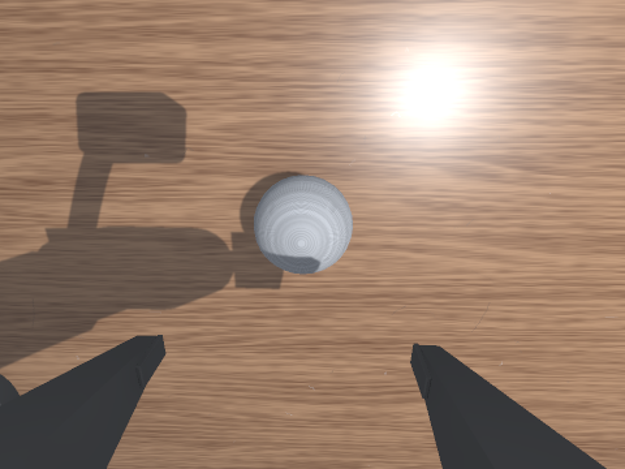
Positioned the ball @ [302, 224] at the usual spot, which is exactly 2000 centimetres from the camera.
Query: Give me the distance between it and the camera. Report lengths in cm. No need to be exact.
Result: I think there's been a mix-up: it looks like 19 centimetres, not 2000 centimetres.
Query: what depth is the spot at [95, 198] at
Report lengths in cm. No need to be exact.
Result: About 25 centimetres.
